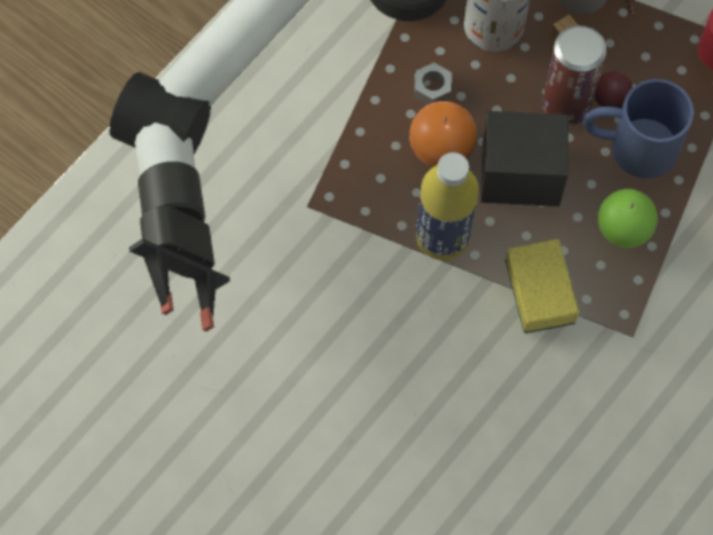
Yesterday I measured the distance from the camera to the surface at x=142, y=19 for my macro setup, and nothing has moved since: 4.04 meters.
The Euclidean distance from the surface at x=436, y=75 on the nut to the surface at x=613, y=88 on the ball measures 0.24 meters.
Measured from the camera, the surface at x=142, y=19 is 4.04 meters away.
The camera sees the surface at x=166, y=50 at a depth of 4.02 meters.
